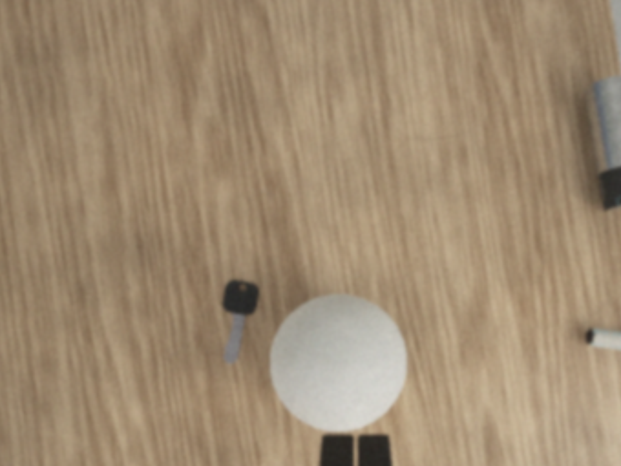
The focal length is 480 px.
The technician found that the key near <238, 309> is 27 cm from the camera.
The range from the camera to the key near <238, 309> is 27 cm.
